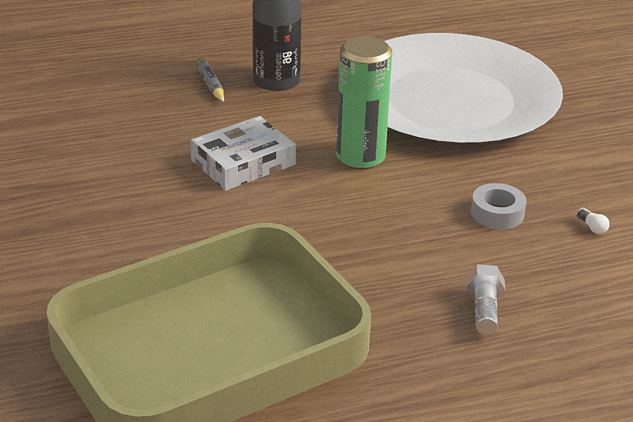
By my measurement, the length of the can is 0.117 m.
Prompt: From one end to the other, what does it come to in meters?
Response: 0.117

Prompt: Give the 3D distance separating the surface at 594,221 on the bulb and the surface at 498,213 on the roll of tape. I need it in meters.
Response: 0.079

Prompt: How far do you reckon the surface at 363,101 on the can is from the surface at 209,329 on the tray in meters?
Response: 0.257

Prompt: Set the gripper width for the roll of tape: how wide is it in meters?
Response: 0.043

